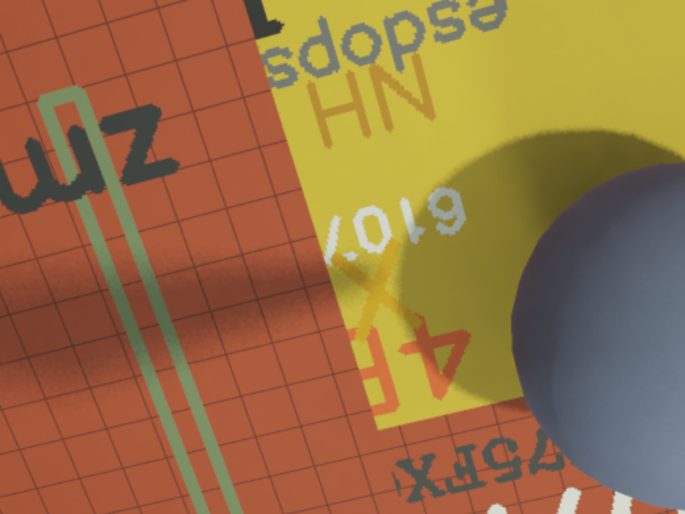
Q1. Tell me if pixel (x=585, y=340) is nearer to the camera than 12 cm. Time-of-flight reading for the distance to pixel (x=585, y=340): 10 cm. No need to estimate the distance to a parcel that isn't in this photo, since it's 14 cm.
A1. Yes

